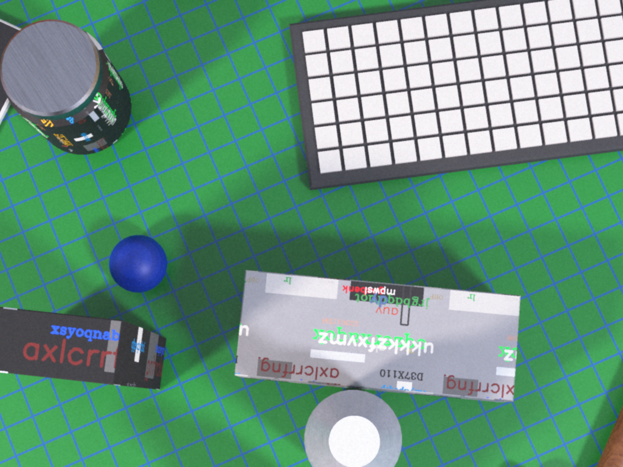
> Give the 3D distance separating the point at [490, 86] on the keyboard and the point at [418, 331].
20.7 centimeters
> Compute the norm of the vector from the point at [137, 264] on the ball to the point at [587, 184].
34.4 centimeters
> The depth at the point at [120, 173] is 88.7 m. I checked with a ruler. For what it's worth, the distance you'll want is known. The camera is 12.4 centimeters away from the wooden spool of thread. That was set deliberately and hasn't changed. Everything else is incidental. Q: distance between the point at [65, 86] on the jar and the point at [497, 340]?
34.1 centimeters
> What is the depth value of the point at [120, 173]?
About 88.7 centimeters, going by the photo. Is 88.7 m a typo?
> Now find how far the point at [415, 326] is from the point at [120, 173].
26.3 centimeters
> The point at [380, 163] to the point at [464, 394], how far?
19 centimeters
